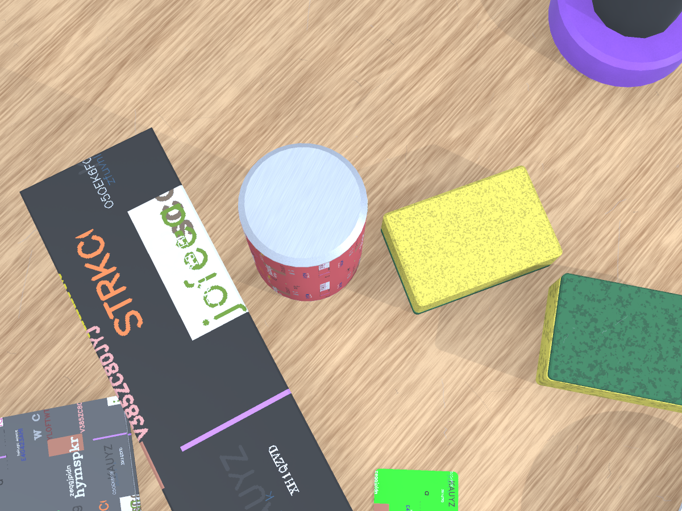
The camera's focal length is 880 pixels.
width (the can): 7.2 cm
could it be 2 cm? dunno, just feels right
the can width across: 7.2 cm
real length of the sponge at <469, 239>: 10.4 cm
